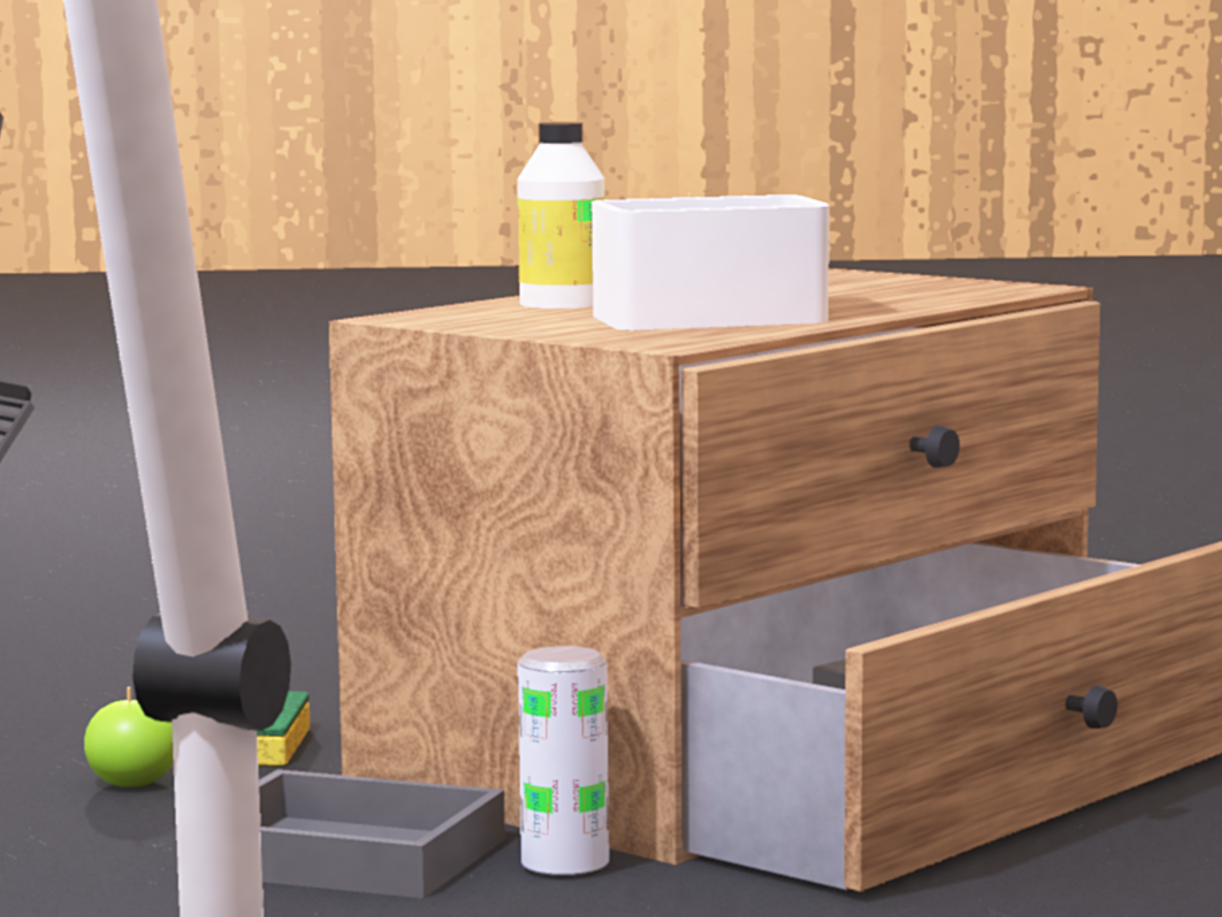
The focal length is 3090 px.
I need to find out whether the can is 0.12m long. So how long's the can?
0.14m
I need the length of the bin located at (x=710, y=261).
0.15m
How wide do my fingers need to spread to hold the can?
0.05m
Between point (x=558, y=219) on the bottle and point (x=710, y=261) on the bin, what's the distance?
0.15m
